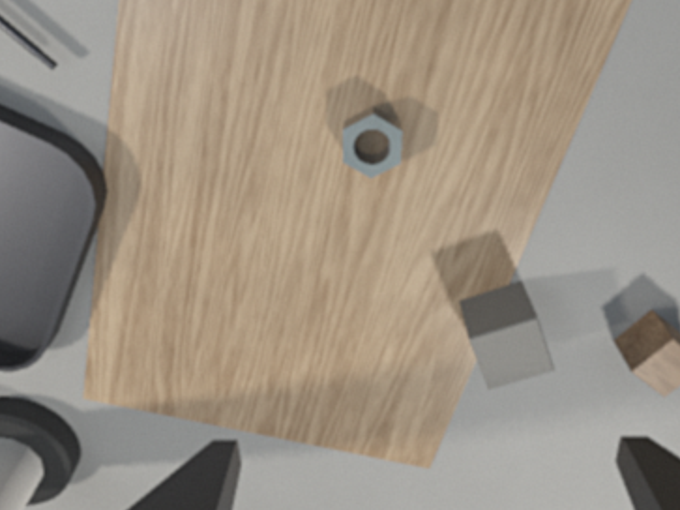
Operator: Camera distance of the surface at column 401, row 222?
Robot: About 37.9 cm from the camera.
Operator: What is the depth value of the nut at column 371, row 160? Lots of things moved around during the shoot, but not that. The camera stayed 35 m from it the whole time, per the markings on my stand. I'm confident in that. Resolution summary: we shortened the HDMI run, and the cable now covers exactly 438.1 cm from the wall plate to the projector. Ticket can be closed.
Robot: I think there's been a mix-up: it looks like 35 cm, not 35 m.
